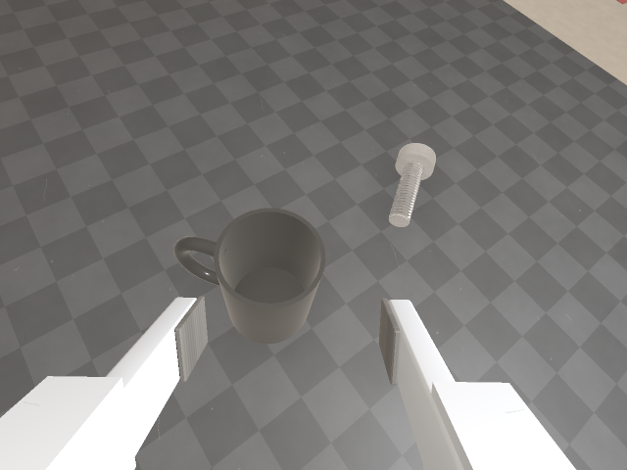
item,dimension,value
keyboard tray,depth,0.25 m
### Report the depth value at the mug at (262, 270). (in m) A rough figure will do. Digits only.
0.3

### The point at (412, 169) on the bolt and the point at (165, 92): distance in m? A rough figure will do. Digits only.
0.28

